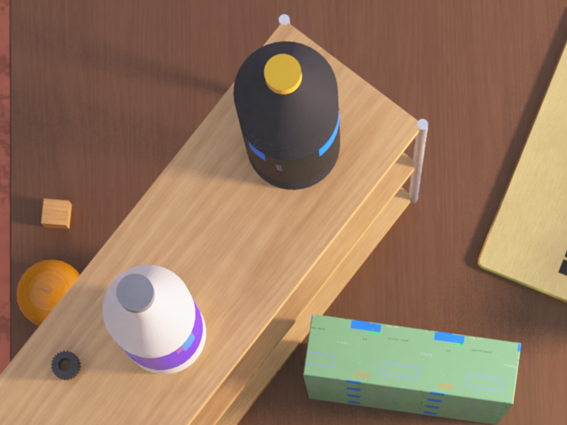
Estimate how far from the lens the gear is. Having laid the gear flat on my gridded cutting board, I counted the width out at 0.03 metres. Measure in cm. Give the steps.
Actual span = 3.0 cm (given)
Endpoints: (54, 355), (77, 374)
Apparent span = √((77 − 54)² + (374 − 355)²) = 30 px
Focal length ≈ 2440 px
Distance from the camera = focal length × actual span ÷ apparent span = 2440 × 3.0 ÷ 30 = 244.0 cm
